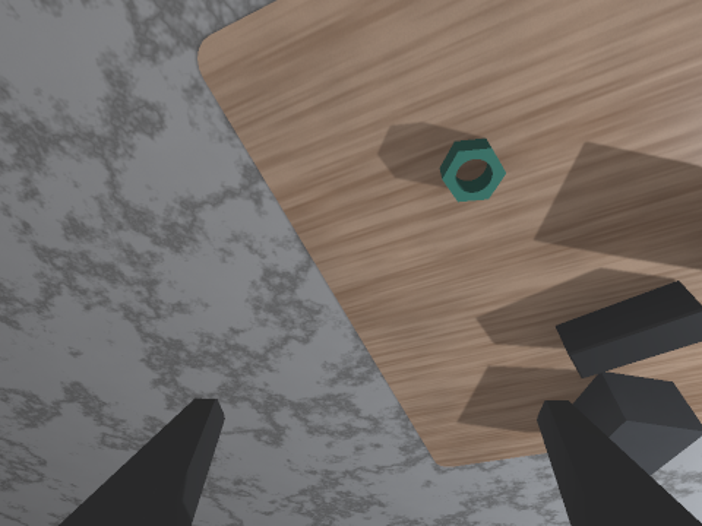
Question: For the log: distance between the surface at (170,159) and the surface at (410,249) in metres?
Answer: 0.135 meters

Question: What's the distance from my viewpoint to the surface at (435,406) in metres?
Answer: 0.314 meters

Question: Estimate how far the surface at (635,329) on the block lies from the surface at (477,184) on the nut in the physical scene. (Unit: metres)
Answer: 0.129 meters

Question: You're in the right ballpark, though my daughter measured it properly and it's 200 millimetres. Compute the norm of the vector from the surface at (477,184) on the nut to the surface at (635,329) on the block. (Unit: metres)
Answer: 0.2 meters

